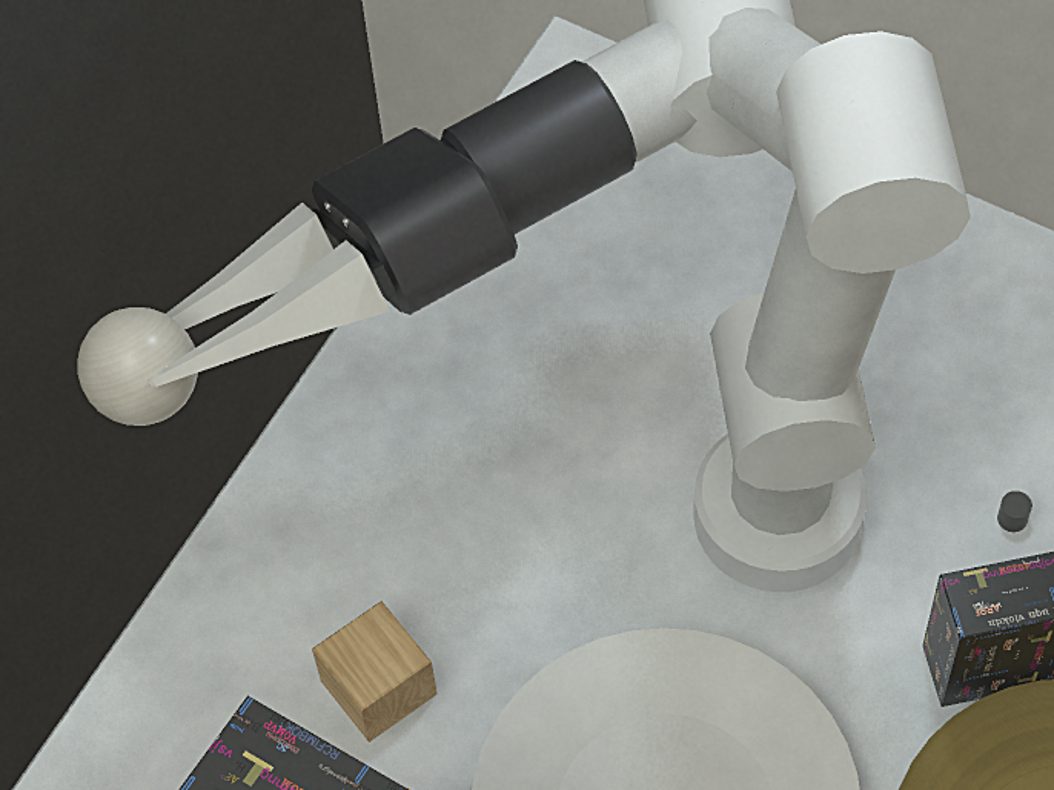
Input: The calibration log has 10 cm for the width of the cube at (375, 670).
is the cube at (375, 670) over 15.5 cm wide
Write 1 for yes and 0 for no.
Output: 0
